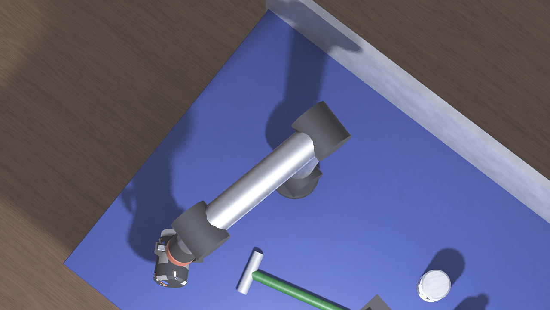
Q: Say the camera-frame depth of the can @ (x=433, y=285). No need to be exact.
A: approximately 361cm
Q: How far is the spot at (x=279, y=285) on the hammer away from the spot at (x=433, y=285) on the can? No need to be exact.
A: approximately 39cm
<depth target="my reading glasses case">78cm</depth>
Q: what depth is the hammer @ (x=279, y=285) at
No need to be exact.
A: approximately 369cm
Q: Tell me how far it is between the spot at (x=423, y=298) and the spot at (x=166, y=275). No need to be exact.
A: approximately 67cm
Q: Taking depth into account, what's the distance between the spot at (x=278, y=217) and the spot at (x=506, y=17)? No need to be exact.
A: approximately 125cm
